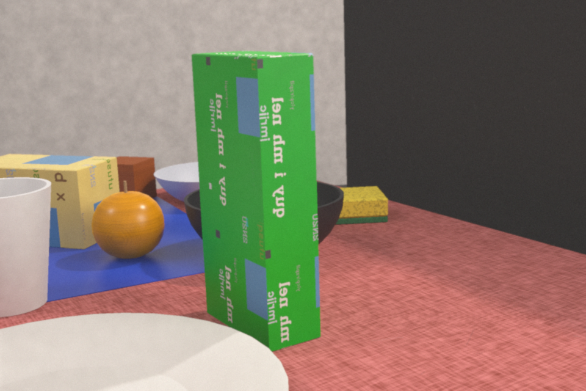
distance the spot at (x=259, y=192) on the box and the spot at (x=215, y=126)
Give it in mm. 62
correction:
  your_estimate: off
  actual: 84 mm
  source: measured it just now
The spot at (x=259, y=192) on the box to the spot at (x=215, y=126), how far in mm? 84
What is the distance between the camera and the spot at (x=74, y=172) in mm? 945
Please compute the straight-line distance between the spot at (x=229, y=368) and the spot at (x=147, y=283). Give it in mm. 272
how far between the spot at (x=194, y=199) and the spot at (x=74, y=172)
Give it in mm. 149
